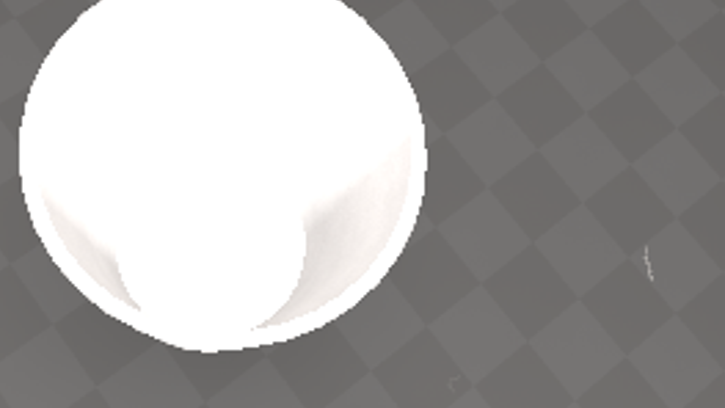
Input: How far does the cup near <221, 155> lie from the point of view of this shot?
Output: About 30.5 centimeters
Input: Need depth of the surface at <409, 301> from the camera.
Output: About 30.7 centimeters
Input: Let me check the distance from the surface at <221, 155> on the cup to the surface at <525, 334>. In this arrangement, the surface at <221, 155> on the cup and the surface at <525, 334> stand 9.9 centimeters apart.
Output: 9.9 centimeters
